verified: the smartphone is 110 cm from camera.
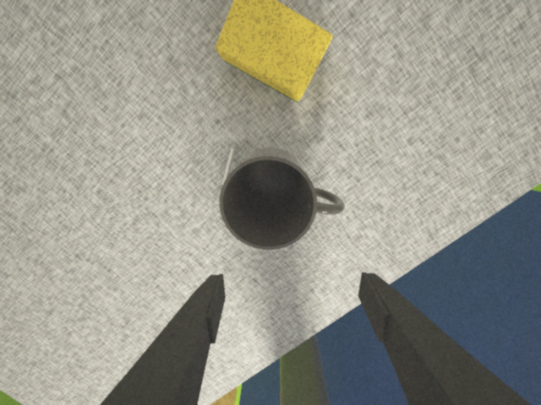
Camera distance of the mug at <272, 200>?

Estimated at 31.7 cm.

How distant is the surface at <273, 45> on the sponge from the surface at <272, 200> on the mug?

Straight line: 17 cm.

